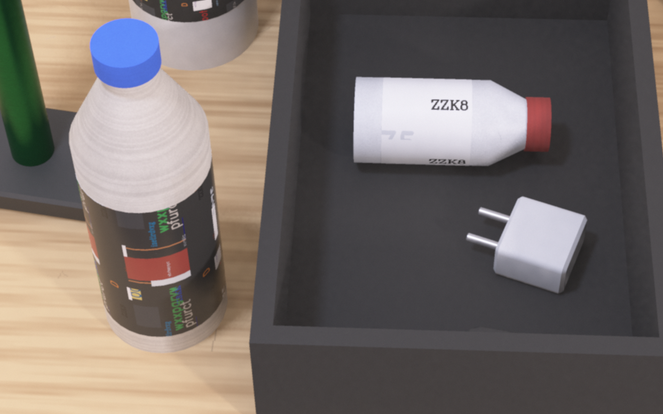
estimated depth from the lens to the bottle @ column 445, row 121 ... 88.4 centimetres
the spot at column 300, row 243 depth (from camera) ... 88.6 centimetres
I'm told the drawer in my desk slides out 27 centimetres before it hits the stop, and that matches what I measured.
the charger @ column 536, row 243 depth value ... 85.5 centimetres
